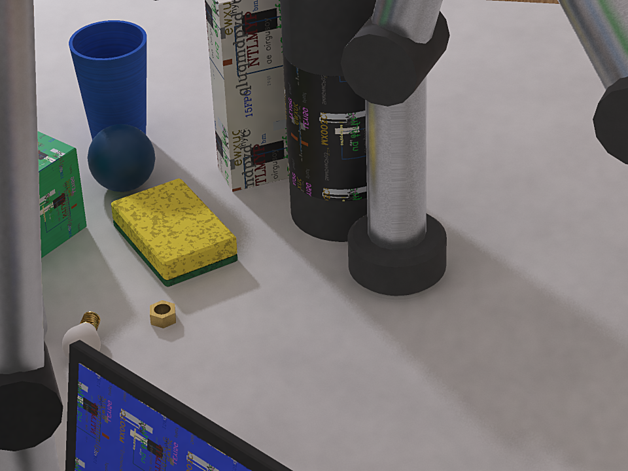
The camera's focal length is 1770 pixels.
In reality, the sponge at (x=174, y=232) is 0.07 m wide.
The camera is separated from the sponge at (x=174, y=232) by 1.4 m.
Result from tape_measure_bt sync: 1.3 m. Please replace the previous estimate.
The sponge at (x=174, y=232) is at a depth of 1.3 m.
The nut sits 1.26 m from the camera.
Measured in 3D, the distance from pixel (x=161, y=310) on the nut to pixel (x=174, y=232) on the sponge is 0.07 m.
